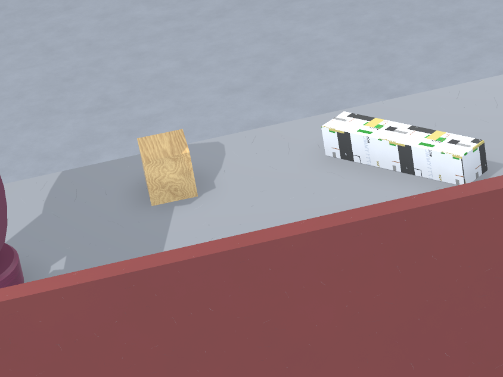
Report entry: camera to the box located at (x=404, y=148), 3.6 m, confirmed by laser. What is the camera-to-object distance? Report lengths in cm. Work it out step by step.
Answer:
Depth = 360.0 cm (from the question)
So the depth is 360.0 cm.
